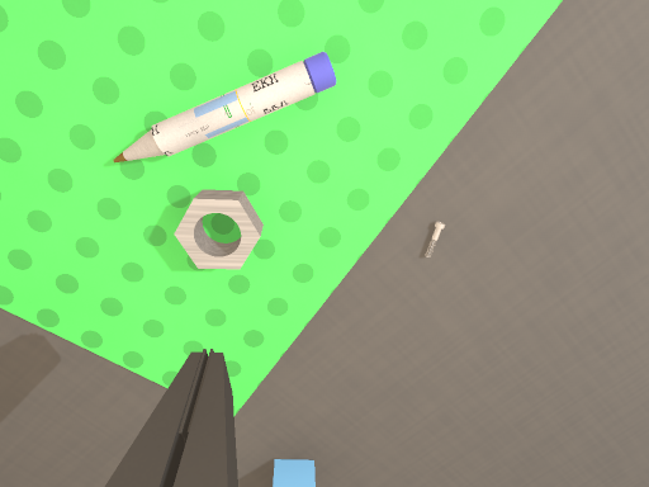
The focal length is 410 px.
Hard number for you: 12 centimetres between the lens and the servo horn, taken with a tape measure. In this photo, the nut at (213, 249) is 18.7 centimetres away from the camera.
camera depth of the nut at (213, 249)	18.7 centimetres
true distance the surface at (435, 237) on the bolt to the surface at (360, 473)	16.4 centimetres
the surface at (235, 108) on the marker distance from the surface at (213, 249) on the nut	6.3 centimetres
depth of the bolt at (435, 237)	20.1 centimetres
